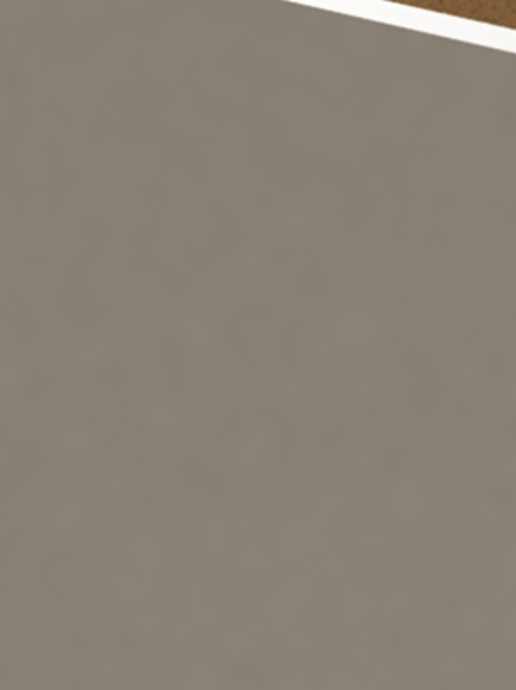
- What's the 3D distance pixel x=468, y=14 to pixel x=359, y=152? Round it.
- roughly 0.89m
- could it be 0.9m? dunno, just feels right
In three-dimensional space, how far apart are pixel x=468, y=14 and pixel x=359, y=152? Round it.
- roughly 0.89m
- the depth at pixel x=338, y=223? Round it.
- roughly 0.92m
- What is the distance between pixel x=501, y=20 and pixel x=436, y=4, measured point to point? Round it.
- roughly 0.07m
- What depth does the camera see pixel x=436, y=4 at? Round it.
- roughly 1.75m
